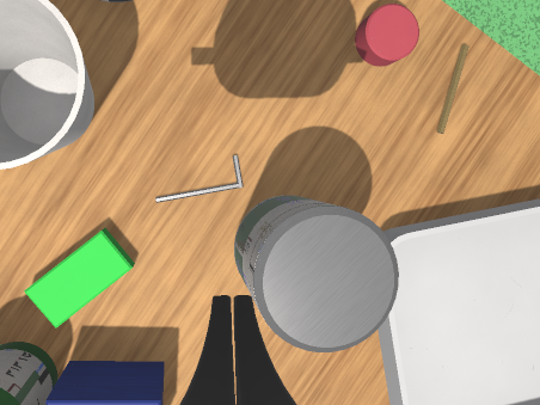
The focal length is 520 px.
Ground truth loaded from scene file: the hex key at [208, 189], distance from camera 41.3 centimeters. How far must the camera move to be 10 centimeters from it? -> 31.3 centimeters
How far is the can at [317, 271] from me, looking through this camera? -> 30.1 centimeters
